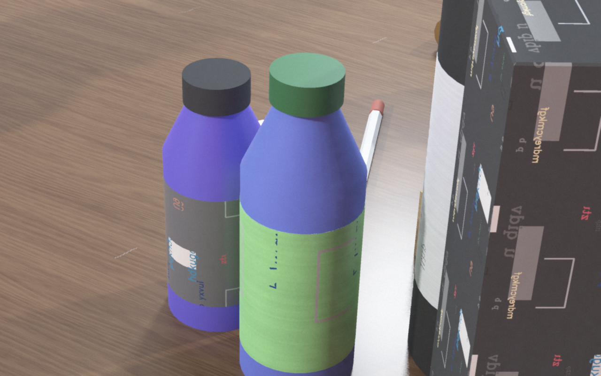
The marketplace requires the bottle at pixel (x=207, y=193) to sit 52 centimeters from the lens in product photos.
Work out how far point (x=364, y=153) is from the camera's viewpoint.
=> 68.2 centimeters
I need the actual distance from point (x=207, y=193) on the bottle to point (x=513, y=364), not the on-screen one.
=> 16.4 centimeters
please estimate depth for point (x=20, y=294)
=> 57.4 centimeters
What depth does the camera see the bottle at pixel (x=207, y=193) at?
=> 51.2 centimeters
